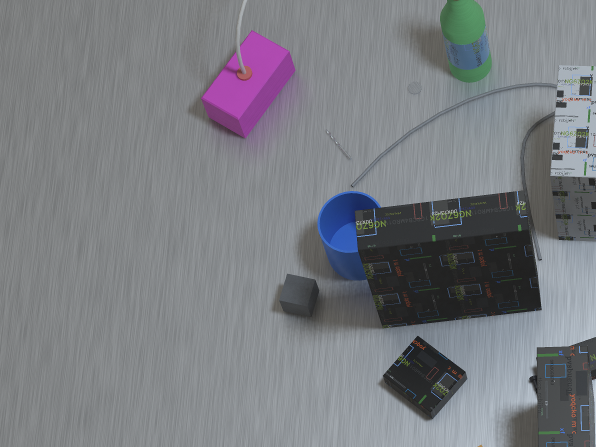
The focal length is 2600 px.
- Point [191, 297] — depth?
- 357 cm.
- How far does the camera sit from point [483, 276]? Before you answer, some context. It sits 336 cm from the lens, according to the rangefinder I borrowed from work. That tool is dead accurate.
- 336 cm.
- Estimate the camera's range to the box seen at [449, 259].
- 330 cm.
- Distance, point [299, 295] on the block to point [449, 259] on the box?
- 28 cm.
